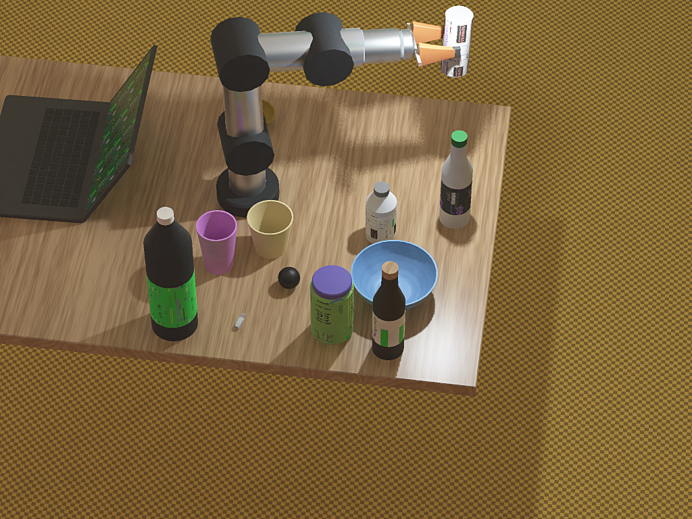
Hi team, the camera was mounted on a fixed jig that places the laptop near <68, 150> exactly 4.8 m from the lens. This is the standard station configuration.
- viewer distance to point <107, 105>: 4.89 m.
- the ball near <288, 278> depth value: 4.53 m.
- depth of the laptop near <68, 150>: 4.8 m.
